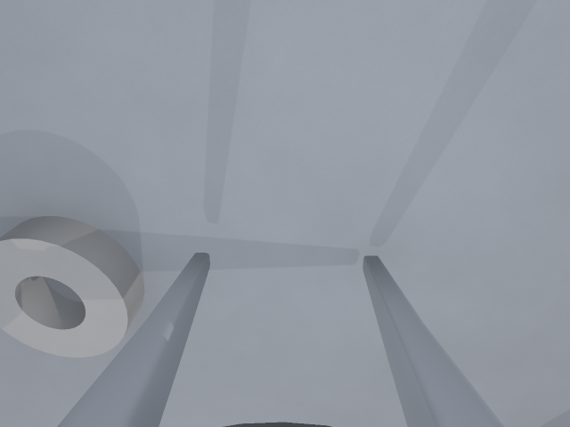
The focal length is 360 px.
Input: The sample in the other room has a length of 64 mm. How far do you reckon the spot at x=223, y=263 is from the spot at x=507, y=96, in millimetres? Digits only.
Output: 133
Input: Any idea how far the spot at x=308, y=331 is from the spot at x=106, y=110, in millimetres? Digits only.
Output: 138
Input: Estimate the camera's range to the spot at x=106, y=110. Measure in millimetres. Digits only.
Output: 141
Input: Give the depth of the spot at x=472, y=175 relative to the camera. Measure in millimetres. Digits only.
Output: 143
